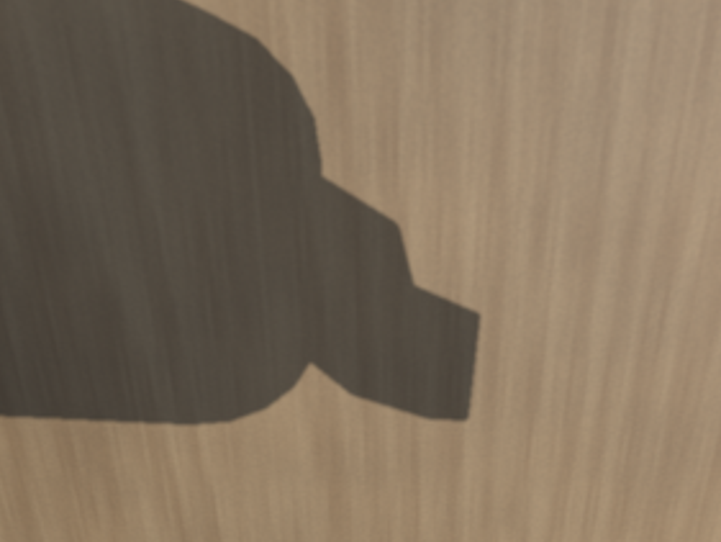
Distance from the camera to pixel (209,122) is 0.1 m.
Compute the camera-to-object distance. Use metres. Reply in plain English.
That's 0.1 m.
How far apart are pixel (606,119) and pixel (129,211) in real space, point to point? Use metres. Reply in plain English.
Straight line: 0.052 m.
